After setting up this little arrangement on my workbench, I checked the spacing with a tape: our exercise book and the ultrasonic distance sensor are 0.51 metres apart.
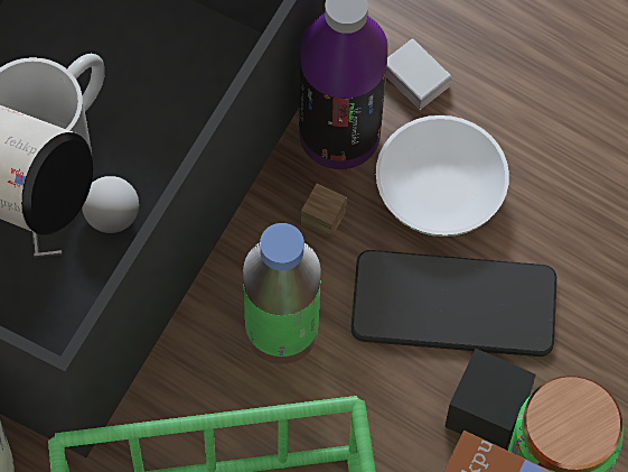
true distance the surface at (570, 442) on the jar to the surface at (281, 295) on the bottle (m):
0.22
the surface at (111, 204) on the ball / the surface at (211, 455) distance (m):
0.21
